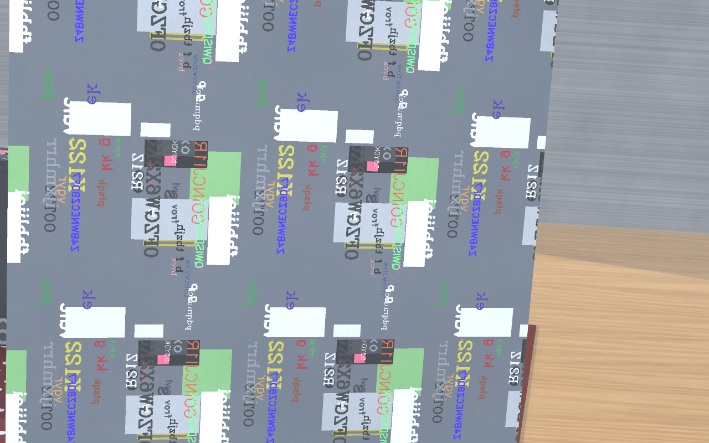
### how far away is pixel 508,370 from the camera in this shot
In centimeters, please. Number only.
40.8

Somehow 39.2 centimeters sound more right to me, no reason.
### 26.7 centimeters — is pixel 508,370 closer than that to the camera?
No.

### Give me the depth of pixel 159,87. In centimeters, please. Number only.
36.6

